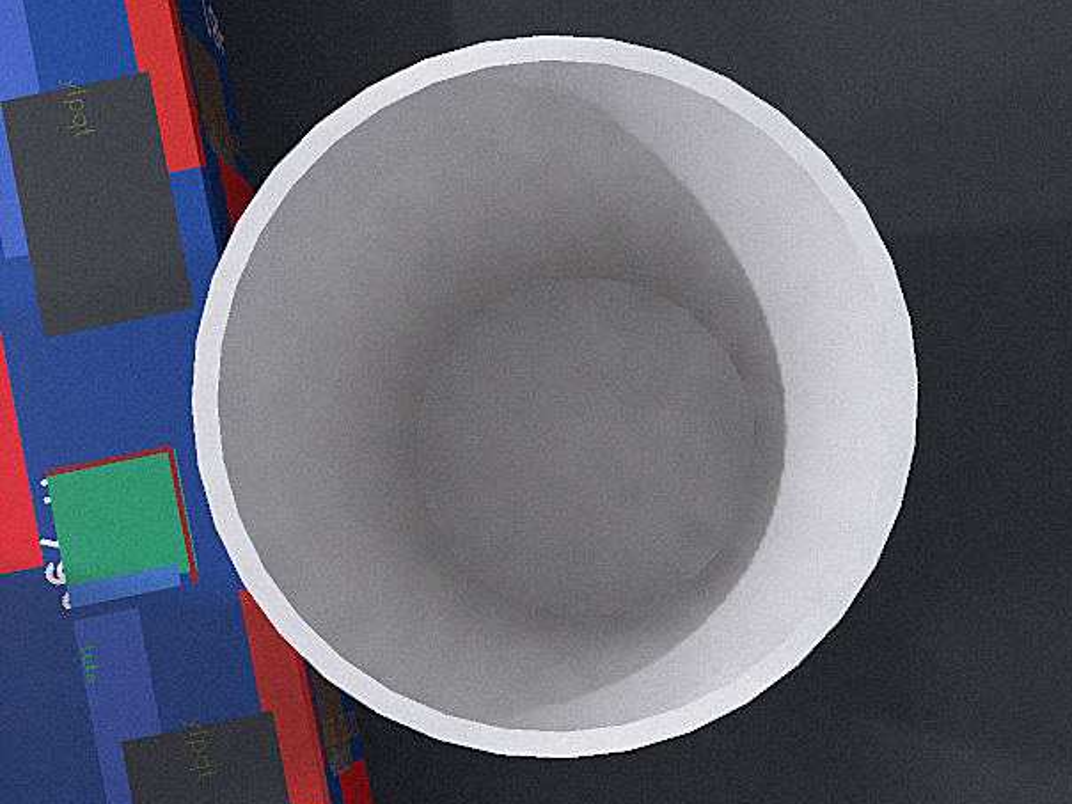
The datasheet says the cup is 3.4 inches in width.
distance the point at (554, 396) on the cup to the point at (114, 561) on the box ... 3 inches.
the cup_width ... 3.4 inches.
